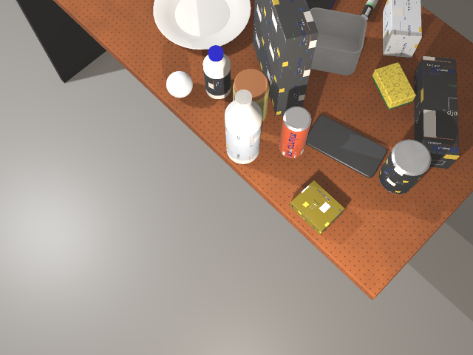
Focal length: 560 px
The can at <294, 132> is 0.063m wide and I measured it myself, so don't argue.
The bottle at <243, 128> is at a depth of 1.246m.
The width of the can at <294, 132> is 0.063m.
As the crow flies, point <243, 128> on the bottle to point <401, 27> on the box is 0.548m.
